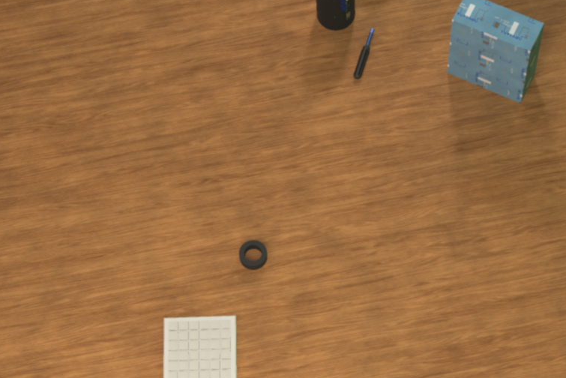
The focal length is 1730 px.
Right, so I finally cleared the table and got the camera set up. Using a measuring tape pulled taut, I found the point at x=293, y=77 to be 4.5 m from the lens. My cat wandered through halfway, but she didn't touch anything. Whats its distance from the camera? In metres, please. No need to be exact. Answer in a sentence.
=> The distance from the camera to the point at x=293, y=77 is 4.5 m.
